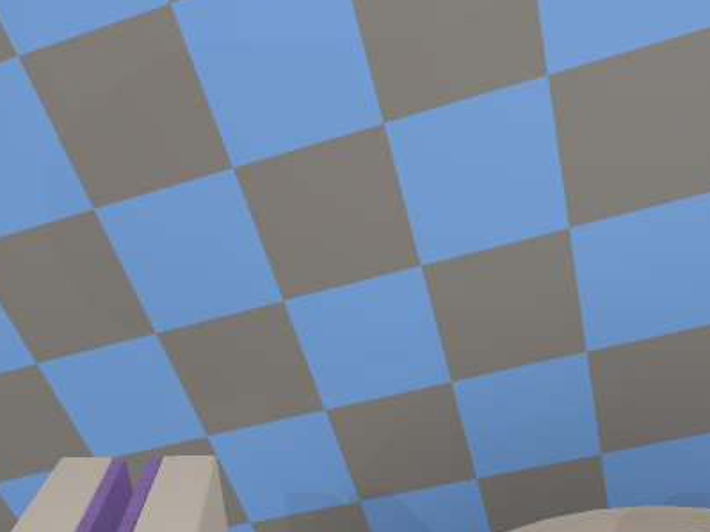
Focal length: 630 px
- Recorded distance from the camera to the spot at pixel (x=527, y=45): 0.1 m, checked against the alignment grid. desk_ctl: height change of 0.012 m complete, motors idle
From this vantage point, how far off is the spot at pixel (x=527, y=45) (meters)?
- 0.1 m.
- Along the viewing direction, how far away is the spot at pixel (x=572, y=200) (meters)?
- About 0.11 m.
